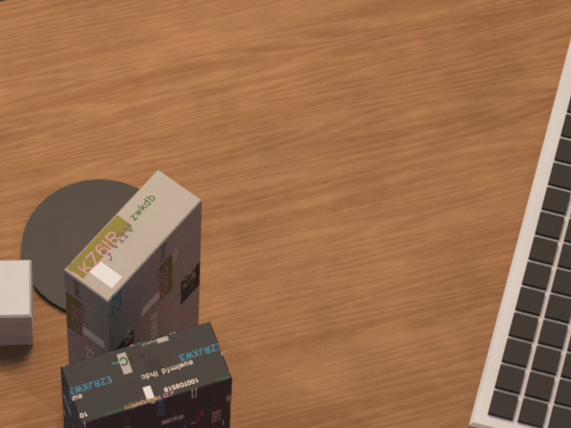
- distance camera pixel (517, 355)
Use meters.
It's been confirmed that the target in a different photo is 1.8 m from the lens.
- 1.97 m.
